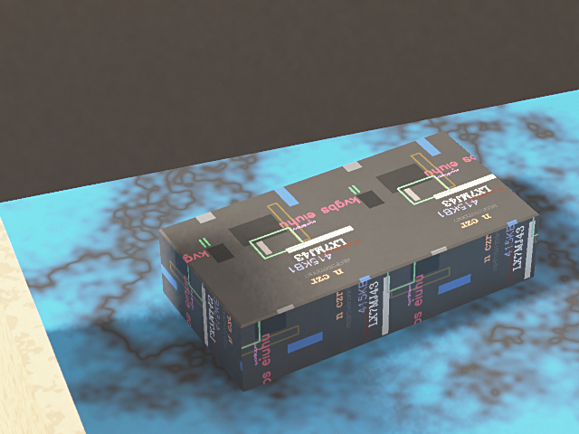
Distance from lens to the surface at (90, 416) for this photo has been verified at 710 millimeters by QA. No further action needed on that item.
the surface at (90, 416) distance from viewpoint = 710 millimeters
